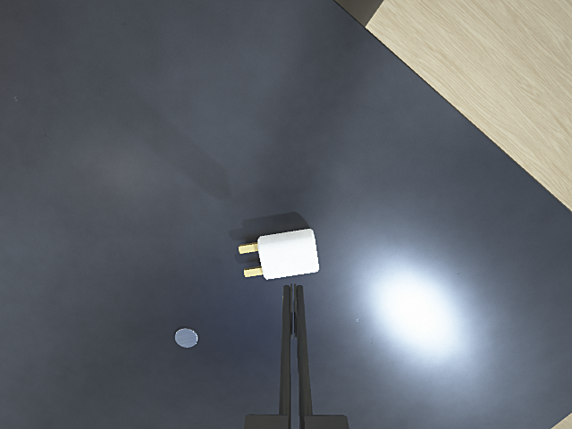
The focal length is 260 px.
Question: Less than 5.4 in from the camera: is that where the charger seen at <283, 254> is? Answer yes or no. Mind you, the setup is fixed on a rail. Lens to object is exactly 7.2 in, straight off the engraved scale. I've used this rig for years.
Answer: no

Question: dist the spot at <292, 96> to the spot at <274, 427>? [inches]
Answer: 6.7 in

